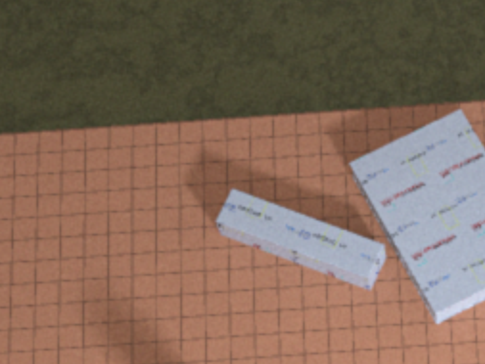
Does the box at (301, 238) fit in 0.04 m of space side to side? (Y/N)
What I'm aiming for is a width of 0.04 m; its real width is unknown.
N
